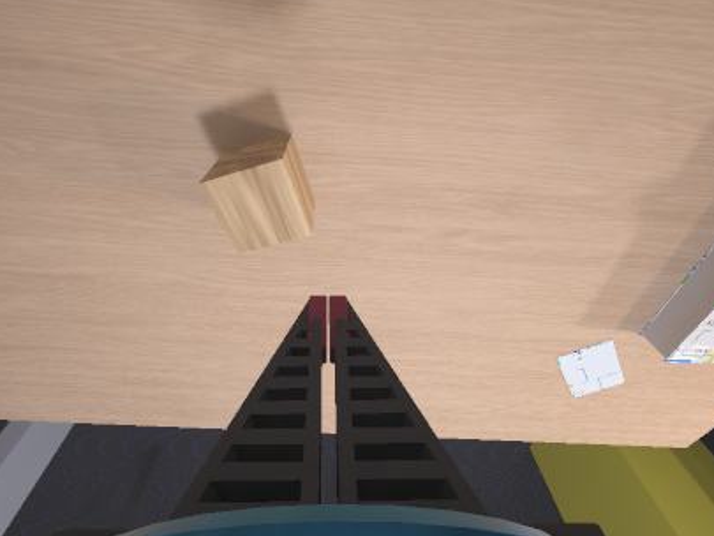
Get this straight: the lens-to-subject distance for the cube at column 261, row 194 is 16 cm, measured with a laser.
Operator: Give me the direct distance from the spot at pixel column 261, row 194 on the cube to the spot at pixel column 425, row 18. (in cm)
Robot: 11.4
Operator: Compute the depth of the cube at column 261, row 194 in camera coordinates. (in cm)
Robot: 16
